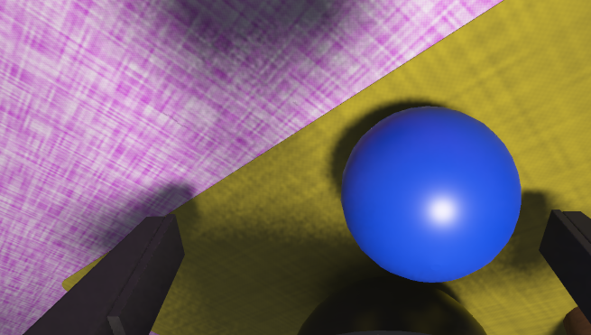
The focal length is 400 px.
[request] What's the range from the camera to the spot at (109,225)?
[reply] 0.165 meters
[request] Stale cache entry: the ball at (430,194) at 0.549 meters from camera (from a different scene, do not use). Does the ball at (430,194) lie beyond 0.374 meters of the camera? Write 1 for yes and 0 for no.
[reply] 0
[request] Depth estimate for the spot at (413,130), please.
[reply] 0.083 meters
